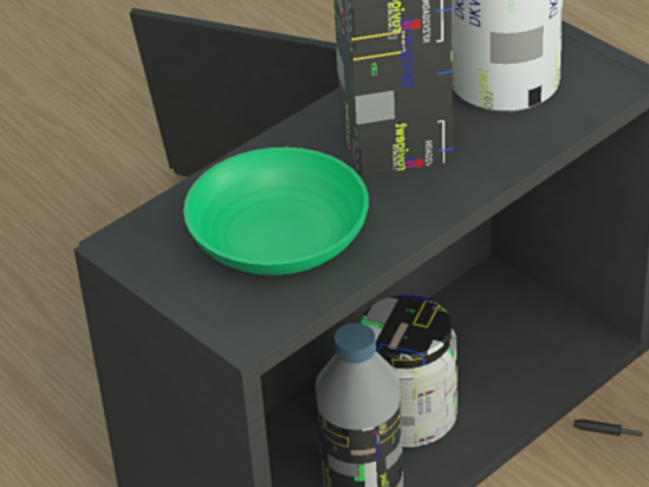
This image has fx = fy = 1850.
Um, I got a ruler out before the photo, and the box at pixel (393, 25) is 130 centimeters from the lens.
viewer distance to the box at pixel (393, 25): 130 centimeters.
